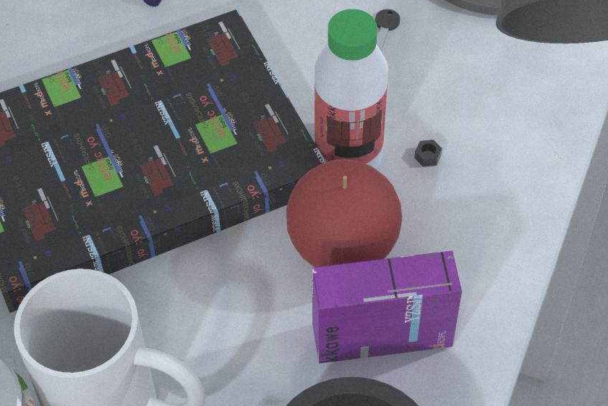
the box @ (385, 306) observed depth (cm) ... 80.6
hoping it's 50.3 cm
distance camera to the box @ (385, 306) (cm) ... 80.6
